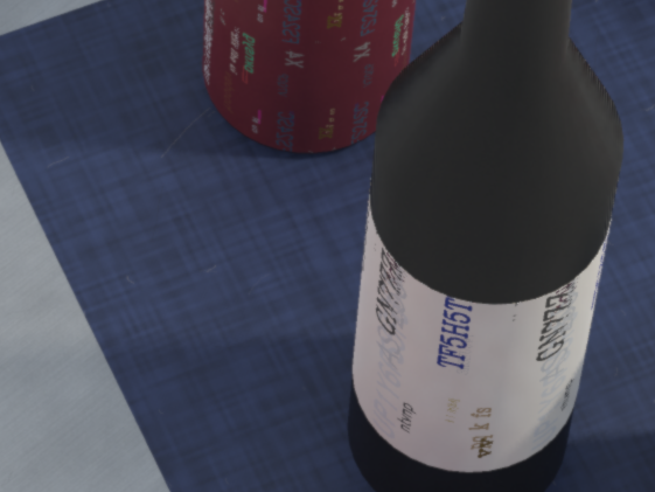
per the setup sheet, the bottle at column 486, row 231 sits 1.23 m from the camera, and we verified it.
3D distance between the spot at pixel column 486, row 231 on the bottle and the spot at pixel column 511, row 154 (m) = 0.03
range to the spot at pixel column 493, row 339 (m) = 1.28
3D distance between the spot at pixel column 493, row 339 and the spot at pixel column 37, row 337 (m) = 0.21
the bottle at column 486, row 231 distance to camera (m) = 1.23
